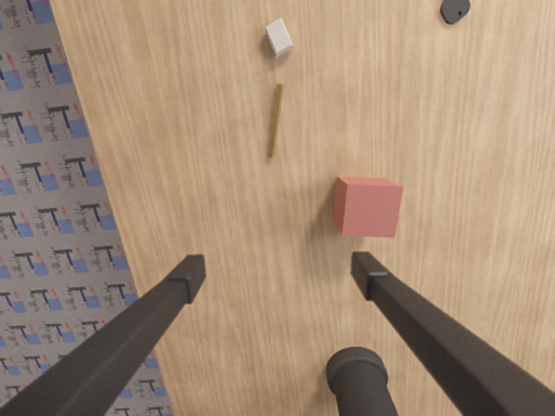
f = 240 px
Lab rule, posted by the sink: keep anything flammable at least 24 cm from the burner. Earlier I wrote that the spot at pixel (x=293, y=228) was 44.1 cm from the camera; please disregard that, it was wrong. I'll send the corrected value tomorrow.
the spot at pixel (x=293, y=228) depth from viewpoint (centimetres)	31.7
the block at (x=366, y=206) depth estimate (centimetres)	24.8
